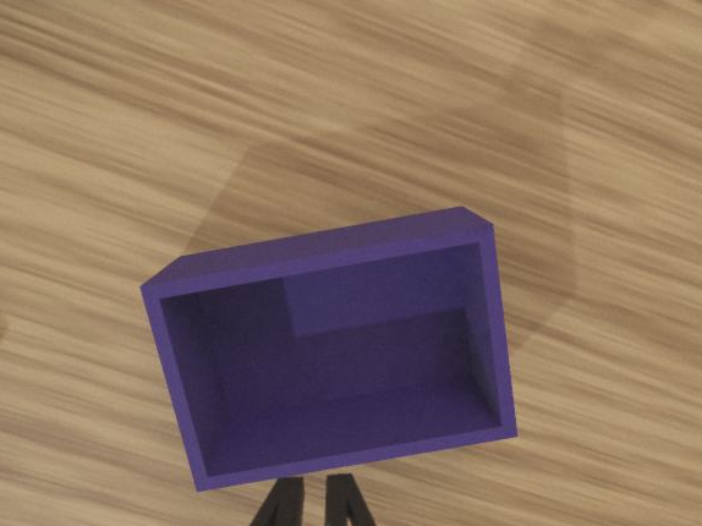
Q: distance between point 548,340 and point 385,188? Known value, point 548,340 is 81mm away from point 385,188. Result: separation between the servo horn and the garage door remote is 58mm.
81mm

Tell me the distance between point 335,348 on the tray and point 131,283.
approximately 74mm

